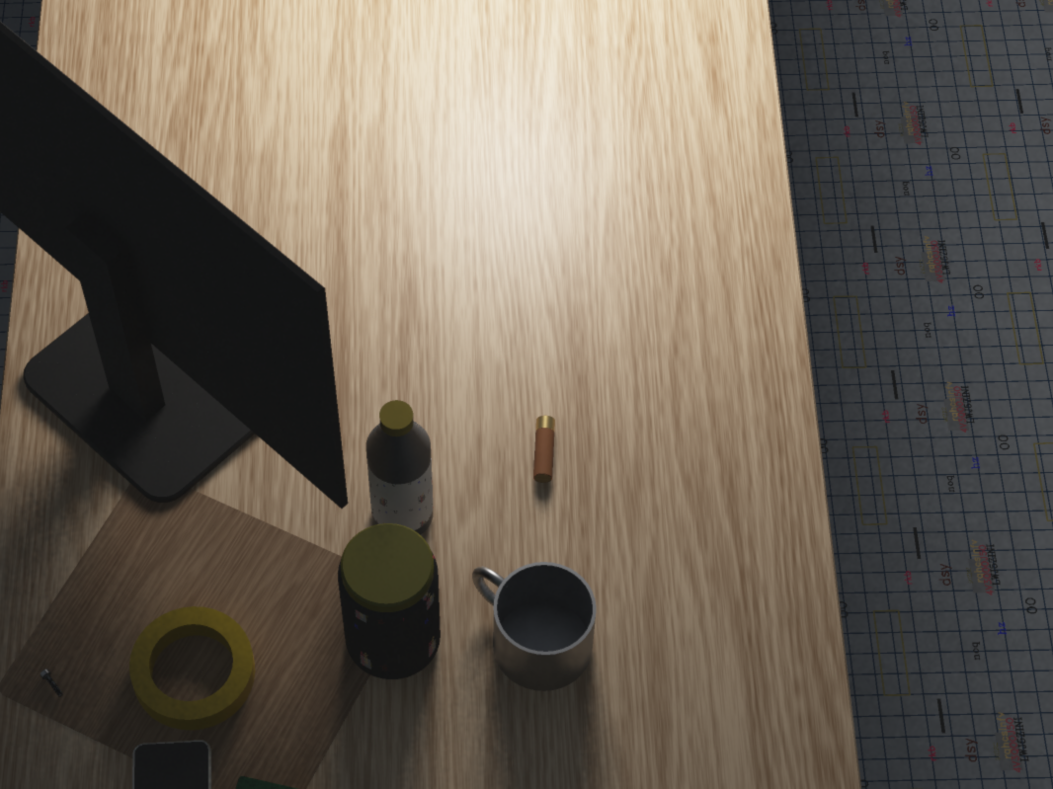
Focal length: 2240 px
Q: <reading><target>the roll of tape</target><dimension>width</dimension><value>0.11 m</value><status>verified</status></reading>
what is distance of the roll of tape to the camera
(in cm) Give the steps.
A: Actual size = 11.0 cm (your figure)
Edge pixels: (133, 683), (252, 653)
Apparent size = sqrt((252 - 133)**2 + (683 - 653)**2) = 123 px
Depth = focal length * actual size / apparent size = 2240 * 11.0 / 123 = 200.3 cm
